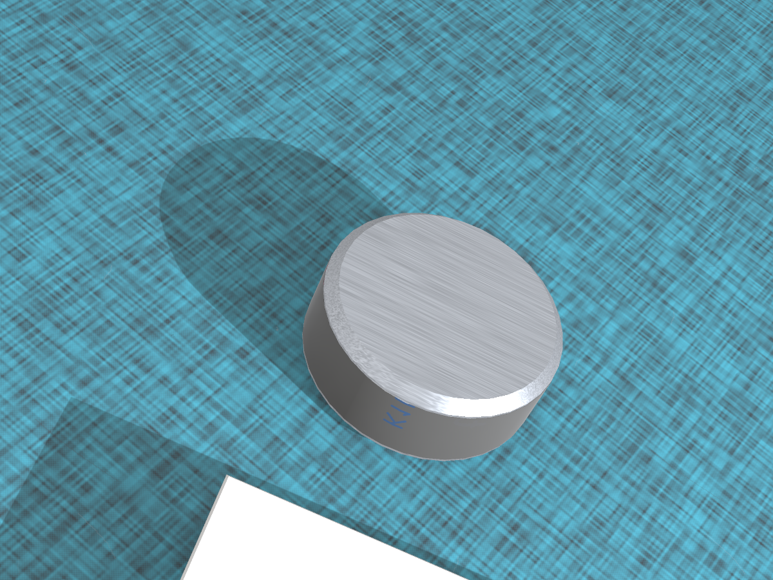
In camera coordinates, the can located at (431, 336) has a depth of 20.9 inches.
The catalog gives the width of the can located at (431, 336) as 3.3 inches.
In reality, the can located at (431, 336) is 3.3 inches wide.
